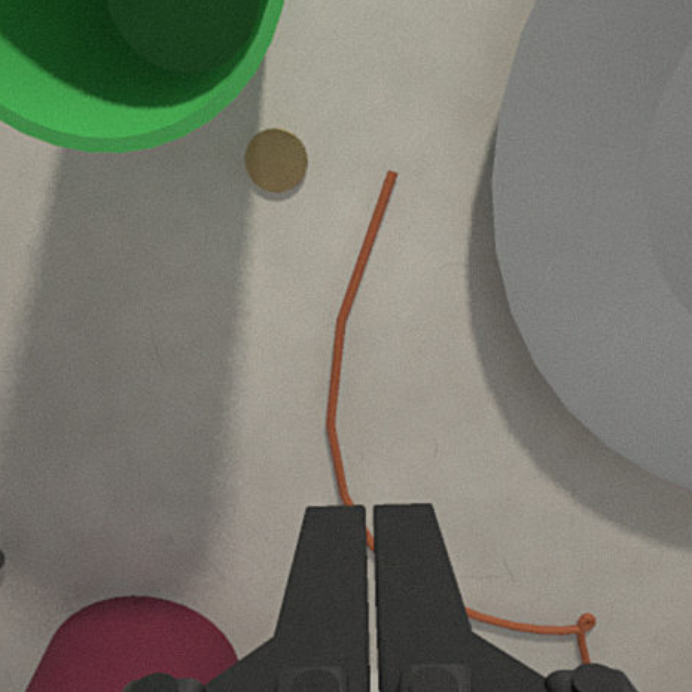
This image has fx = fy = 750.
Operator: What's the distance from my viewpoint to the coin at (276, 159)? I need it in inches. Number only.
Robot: 9.9
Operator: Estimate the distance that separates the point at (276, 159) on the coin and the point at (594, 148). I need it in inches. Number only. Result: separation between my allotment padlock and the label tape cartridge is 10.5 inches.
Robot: 4.1
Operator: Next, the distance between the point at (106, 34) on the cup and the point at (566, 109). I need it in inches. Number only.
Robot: 5.6
